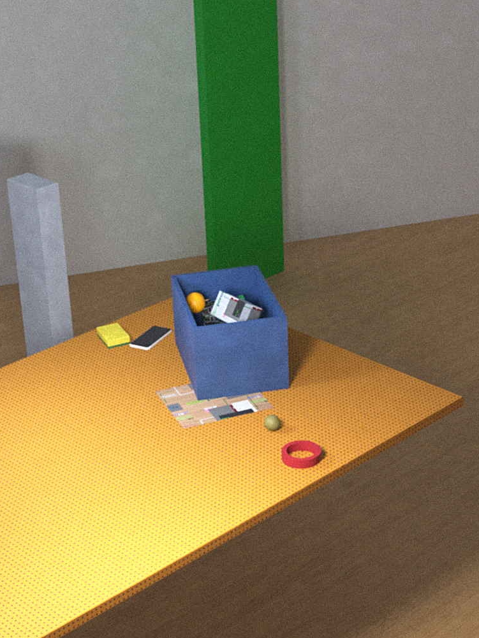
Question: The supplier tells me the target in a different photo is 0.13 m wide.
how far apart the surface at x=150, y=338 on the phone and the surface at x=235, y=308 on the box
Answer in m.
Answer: 0.4

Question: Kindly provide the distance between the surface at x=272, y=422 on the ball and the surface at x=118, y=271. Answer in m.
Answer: 3.04

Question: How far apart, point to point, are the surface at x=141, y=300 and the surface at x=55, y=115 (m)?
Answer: 0.91

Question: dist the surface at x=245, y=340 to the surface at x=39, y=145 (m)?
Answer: 2.76

